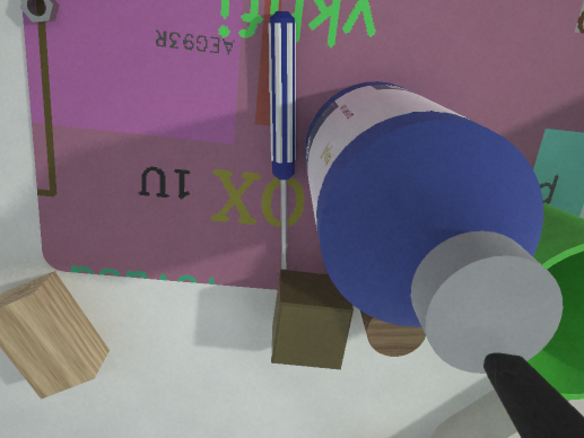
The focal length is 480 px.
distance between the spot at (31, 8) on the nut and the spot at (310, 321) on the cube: 19.6 centimetres
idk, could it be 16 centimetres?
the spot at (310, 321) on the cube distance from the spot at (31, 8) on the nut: 19.6 centimetres
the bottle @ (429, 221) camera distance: 11.9 centimetres
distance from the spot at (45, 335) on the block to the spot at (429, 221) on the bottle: 22.5 centimetres
